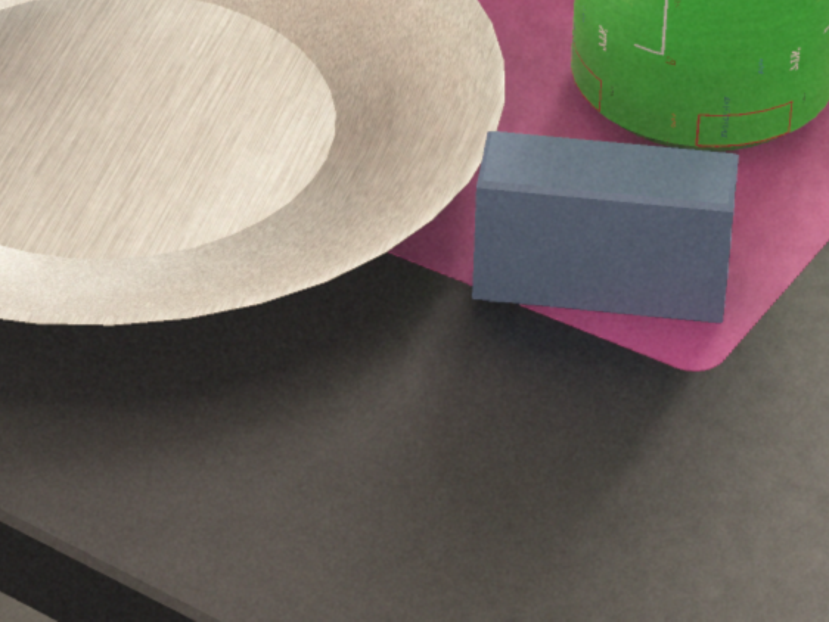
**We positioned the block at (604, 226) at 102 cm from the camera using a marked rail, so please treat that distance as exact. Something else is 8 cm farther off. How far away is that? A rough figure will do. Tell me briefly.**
Going by the figure you gave, it's 110 cm.

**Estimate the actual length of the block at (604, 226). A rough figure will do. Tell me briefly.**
Along its longest axis, the block at (604, 226) measures 7 cm.

